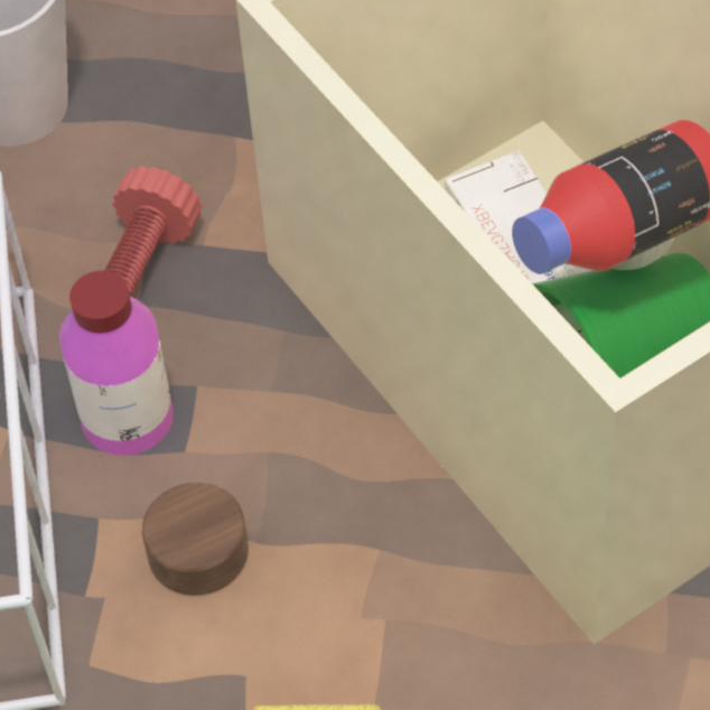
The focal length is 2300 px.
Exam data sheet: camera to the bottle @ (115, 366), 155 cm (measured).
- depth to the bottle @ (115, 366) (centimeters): 155
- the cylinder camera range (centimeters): 156
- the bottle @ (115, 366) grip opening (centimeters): 6
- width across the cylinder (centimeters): 7
